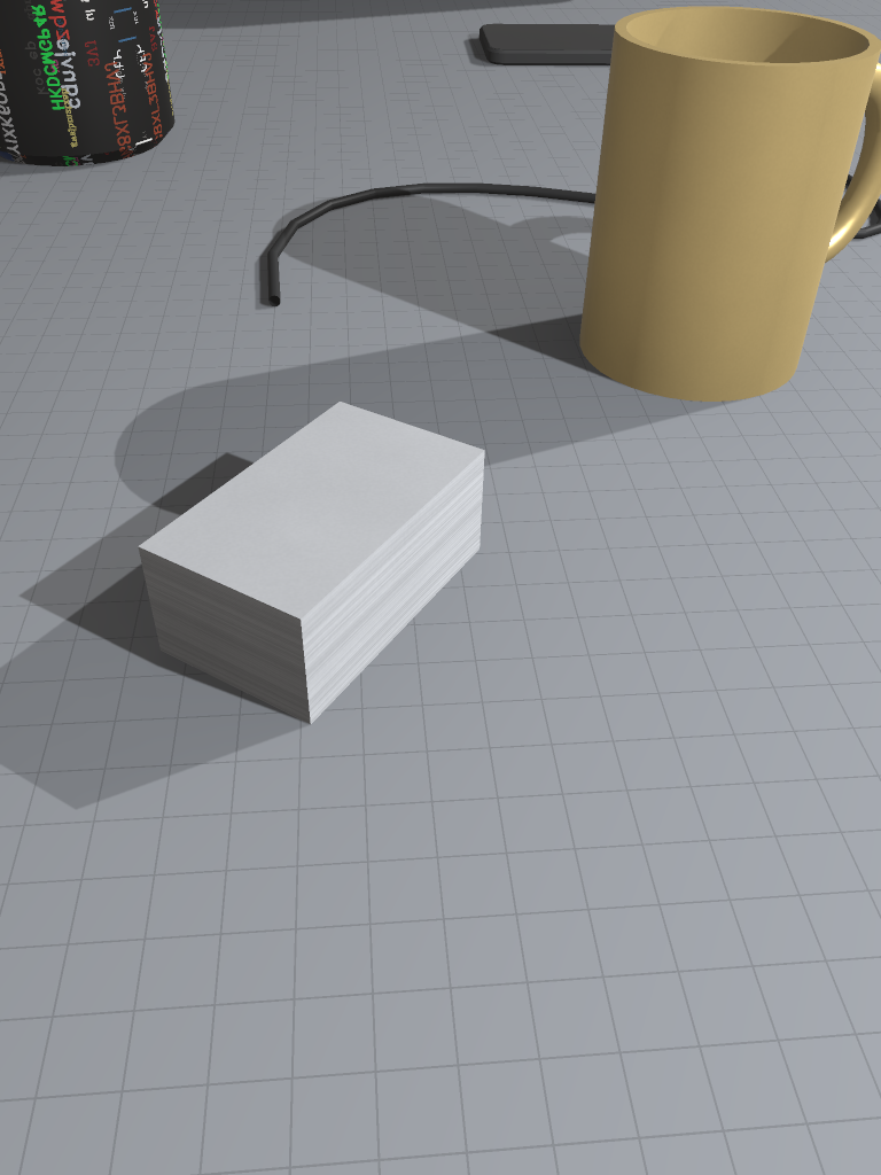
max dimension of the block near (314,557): 72mm
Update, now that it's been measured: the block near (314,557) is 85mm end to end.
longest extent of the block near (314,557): 85mm
